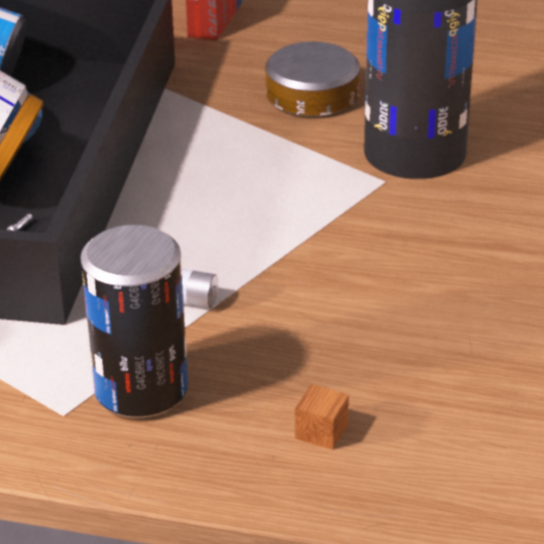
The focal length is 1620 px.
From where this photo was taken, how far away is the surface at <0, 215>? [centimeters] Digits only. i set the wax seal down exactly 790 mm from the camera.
131.5
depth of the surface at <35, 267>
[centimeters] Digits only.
117.4
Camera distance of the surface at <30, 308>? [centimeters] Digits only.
119.8
